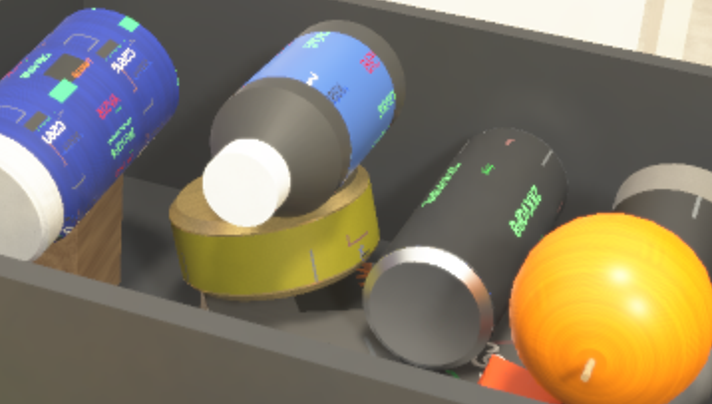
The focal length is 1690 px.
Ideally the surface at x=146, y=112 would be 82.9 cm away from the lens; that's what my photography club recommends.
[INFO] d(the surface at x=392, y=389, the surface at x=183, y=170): 36.3 cm
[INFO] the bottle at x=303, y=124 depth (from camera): 63.6 cm
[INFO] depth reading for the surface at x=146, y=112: 69.2 cm
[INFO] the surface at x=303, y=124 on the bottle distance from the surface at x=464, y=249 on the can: 8 cm
